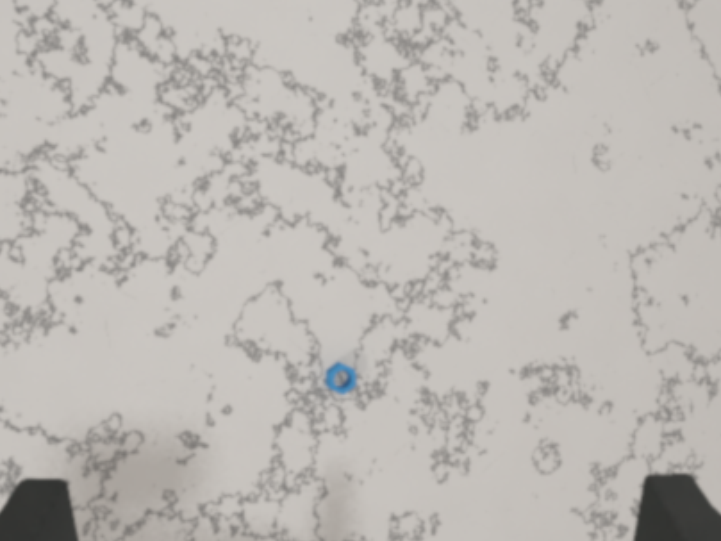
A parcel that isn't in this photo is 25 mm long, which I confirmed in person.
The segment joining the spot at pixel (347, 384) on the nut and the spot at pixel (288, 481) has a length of 65 mm.
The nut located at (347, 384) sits 410 mm from the camera.
